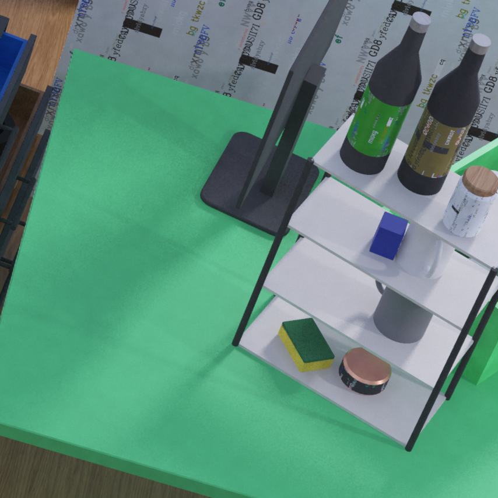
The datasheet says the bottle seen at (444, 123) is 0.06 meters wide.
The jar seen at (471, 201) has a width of 0.05 meters.
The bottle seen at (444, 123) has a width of 0.06 meters.
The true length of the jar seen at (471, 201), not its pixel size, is 0.09 meters.
